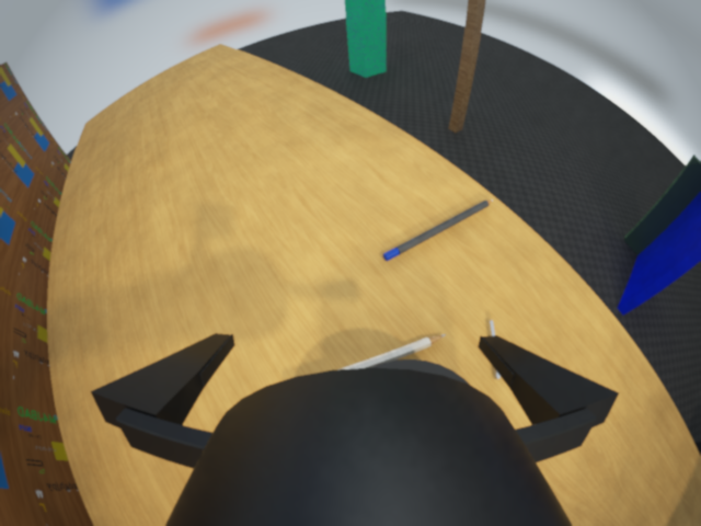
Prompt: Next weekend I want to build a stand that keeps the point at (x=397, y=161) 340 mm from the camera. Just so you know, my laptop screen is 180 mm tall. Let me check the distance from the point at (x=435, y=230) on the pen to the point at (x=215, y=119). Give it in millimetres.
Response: They're about 423 mm apart.

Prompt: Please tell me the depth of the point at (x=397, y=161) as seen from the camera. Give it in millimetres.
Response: Maybe 325 mm.

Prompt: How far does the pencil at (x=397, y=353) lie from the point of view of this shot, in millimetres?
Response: It's roughly 208 mm from the lens.

